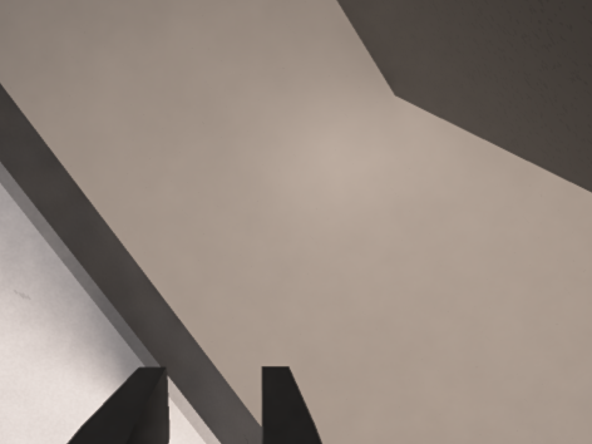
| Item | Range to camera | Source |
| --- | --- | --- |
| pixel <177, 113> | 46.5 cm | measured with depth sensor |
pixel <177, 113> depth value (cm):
46.5
